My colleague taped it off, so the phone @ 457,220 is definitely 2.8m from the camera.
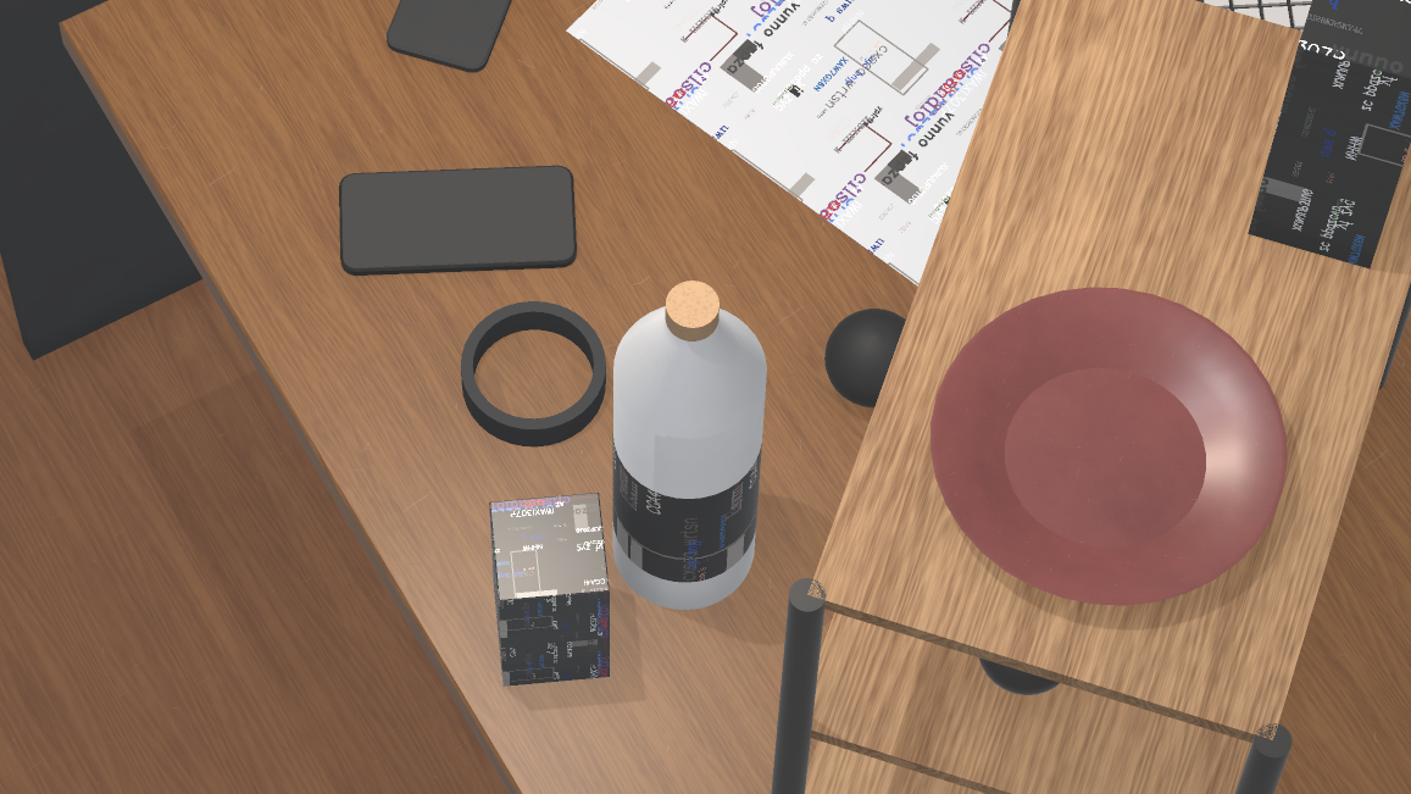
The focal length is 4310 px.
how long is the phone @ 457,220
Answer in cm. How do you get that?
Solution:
Depth = 280.0 cm (your figure)
Edge pixels: (340, 225), (574, 216)
Apparent size = sqrt((574 - 340)^2 + (225 - 216)^2) = 234 px
Real size = depth * apparent size / focal length = 280.0 * 234 / 4310 = 15.2 cm
